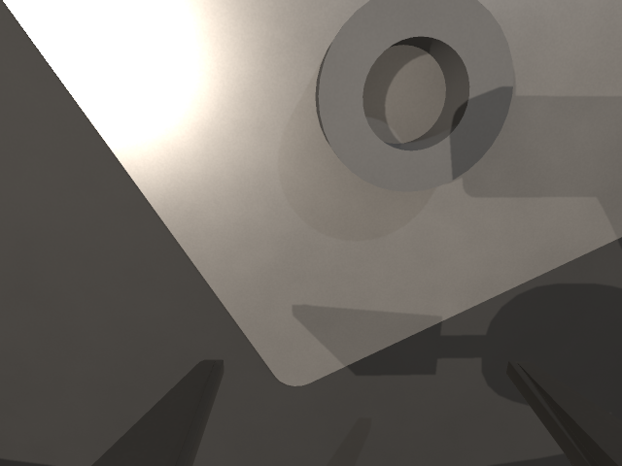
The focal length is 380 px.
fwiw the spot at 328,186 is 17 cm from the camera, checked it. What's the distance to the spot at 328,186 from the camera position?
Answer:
17 cm
